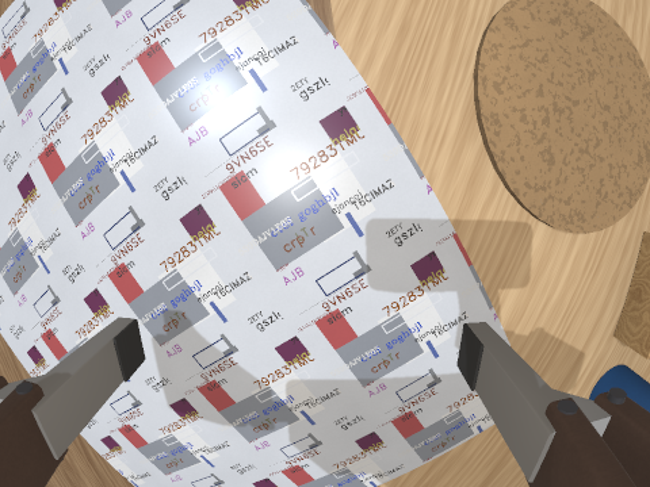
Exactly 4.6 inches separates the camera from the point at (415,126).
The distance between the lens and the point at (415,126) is 4.6 inches.
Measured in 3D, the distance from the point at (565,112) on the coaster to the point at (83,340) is 8.8 inches.
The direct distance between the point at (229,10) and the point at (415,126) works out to 3.1 inches.
